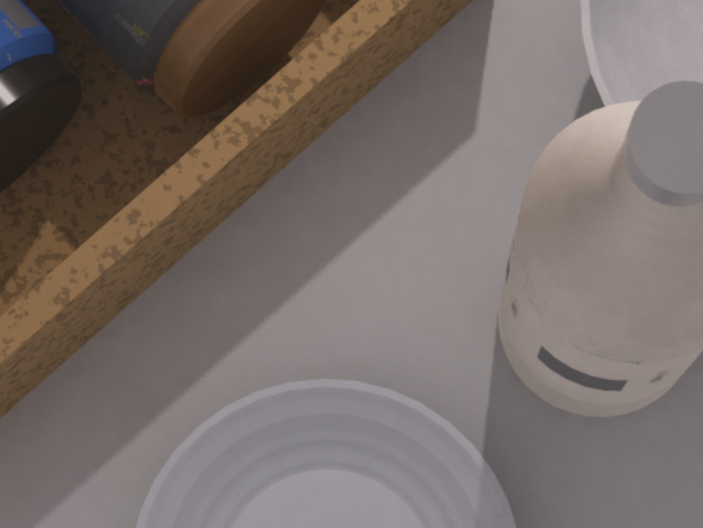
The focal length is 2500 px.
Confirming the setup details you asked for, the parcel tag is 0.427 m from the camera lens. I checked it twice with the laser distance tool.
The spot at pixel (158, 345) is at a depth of 0.944 m.
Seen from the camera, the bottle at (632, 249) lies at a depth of 0.713 m.
